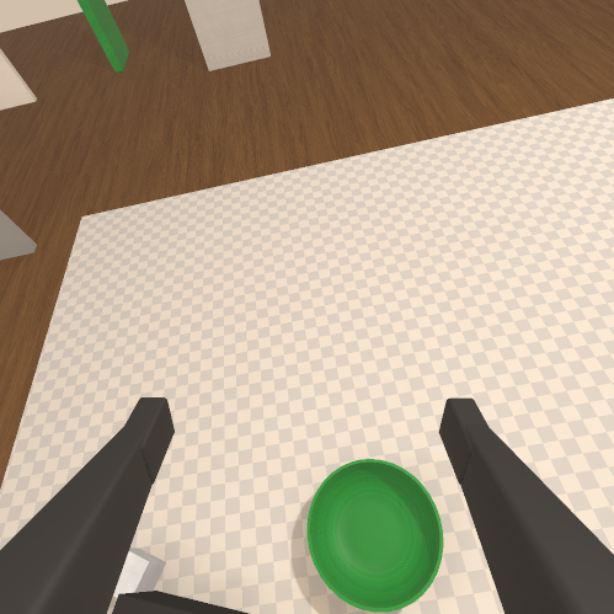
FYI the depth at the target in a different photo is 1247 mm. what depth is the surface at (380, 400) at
Roughly 449 mm.
